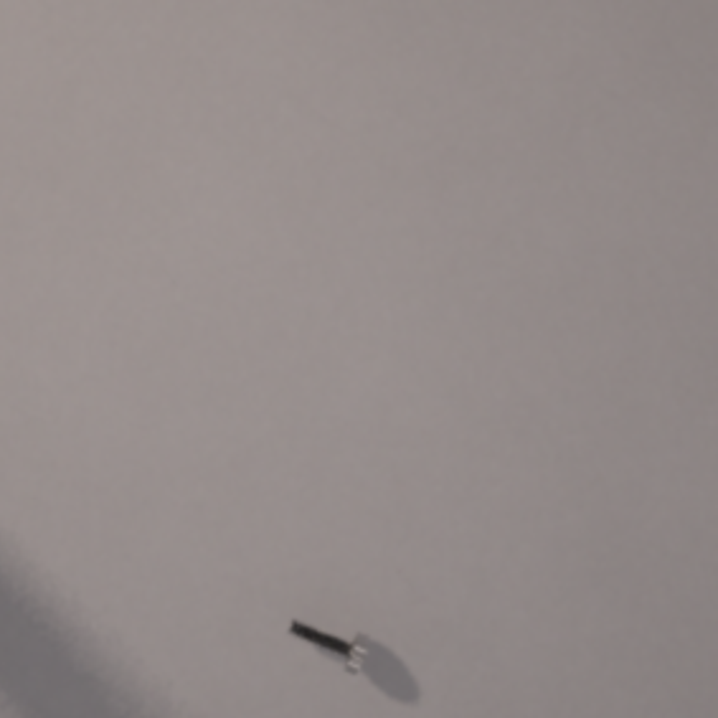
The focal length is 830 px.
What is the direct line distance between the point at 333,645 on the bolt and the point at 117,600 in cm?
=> Roughly 10.9 cm in a straight line.
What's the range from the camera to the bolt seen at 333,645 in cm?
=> Its depth is about 37.5 cm.
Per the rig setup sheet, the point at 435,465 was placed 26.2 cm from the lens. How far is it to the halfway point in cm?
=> Going by the figure you gave, it's 13.1 cm.
